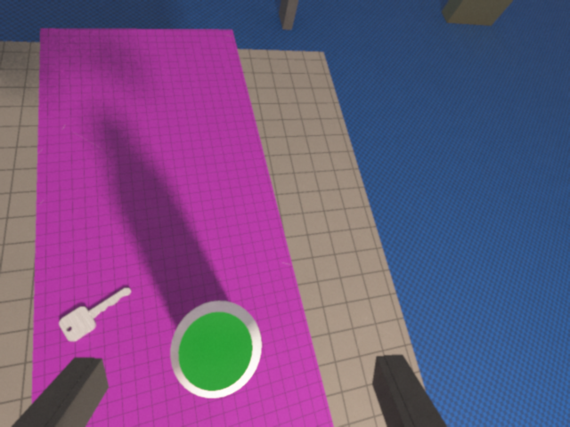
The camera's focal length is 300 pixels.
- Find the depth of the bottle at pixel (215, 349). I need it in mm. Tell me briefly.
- I'd say 126 mm.
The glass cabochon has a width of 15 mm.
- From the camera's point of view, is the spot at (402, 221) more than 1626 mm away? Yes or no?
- no
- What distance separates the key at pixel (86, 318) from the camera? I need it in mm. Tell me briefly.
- The key at pixel (86, 318) sits about 248 mm away.
